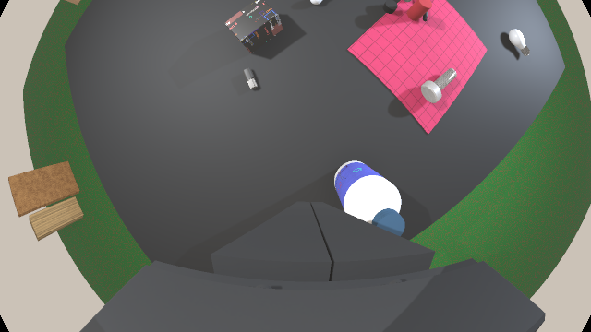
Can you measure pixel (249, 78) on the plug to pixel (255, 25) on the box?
~0.088 m
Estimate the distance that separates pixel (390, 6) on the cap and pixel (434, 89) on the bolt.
~0.166 m
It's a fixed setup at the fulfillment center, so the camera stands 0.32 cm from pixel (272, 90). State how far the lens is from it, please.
Roughly 0.32 m. The 0.32 cm figure must have the wrong number or unit.
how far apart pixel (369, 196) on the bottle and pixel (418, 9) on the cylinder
~0.328 m
